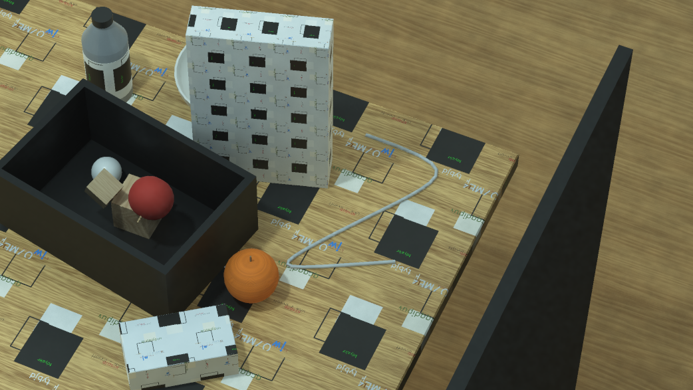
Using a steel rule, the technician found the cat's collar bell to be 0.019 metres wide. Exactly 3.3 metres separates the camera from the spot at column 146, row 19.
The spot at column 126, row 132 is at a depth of 2.4 metres.
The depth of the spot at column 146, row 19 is 3.3 metres.
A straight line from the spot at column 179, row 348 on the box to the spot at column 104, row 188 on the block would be 0.2 metres long.
